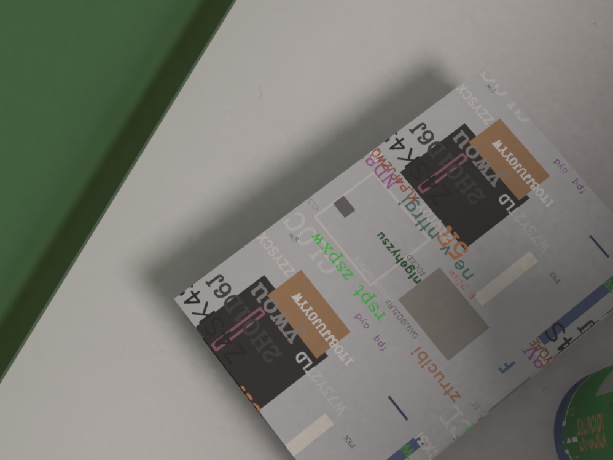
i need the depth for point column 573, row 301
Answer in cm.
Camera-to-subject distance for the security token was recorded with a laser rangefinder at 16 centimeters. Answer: 43
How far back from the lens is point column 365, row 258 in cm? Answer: 43.4
